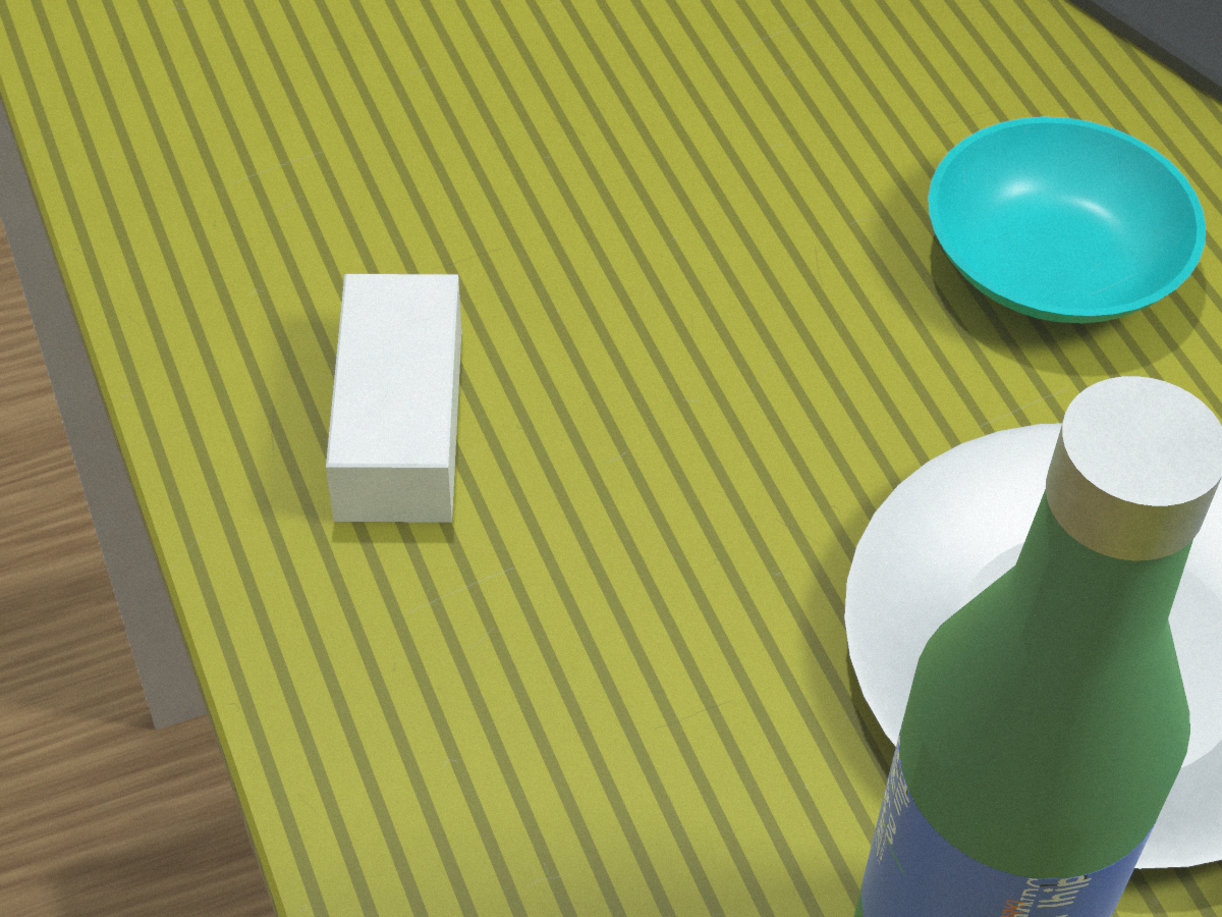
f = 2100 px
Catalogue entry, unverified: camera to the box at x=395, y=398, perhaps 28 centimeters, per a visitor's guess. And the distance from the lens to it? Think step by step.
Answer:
Actual span ≈ 3.8 cm
Edge pixels: (333, 395), (457, 401)
Apparent span = √((457 − 333)² + (401 − 395)²) = 124 px
Distance from the camera = focal length × actual span ÷ apparent span = 2100 × 3.8 ÷ 124 = 64.4 cm
